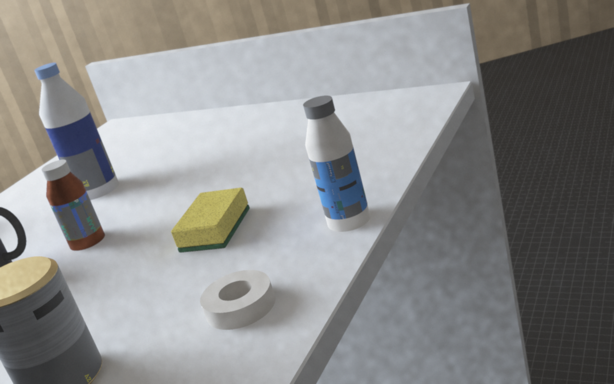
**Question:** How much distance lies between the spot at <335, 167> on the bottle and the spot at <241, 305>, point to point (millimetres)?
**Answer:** 173 millimetres

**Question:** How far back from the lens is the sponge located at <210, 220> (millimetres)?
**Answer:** 794 millimetres

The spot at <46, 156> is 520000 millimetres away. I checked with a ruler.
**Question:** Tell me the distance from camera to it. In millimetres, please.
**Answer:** It looks closer to 3569 millimetres, so I'd double-check that 520000 millimetres.

